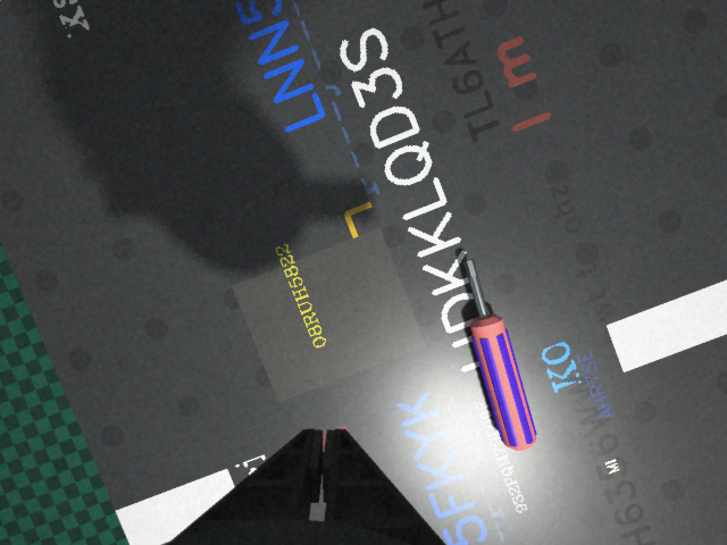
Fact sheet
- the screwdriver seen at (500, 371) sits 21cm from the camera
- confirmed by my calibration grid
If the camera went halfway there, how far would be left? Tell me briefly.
It works out to 10.5cm.

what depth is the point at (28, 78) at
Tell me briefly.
Depth: 22.5cm.

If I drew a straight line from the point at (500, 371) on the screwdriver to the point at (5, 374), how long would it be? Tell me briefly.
139.1cm

